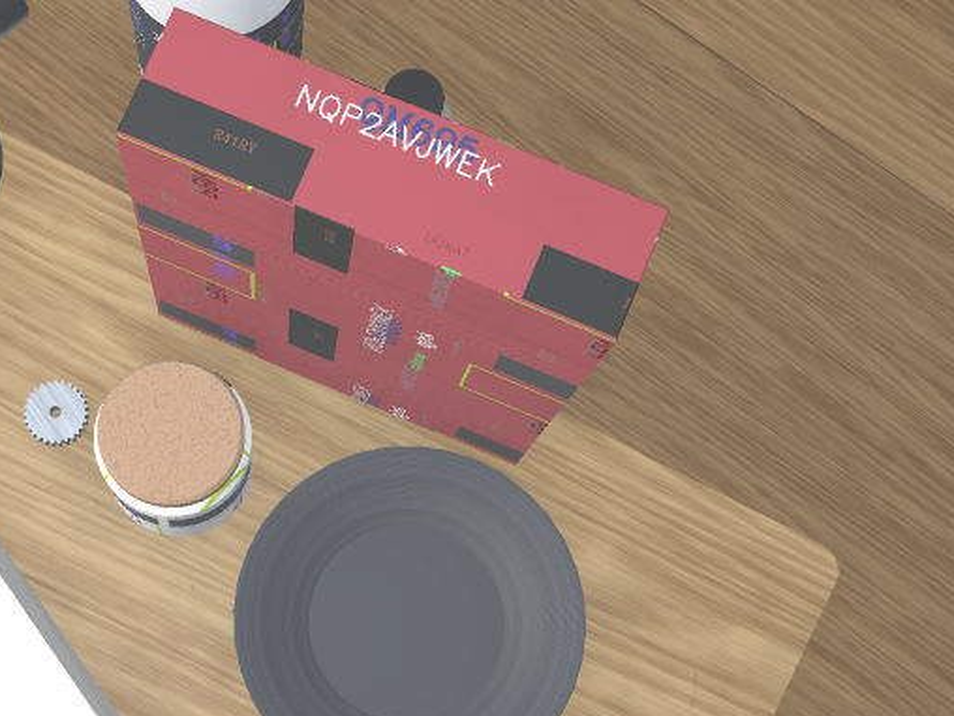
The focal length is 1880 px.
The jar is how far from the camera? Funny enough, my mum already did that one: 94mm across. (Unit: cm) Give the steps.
True size ≈ 9.4 cm (from the question)
Edge pixels: (94, 447), (250, 447)
Size in the image = 250 - 94 = 156 px
Distance from the camera = focal length * true size / size in the image = 1880 * 9.4 / 156 = 113.3 cm
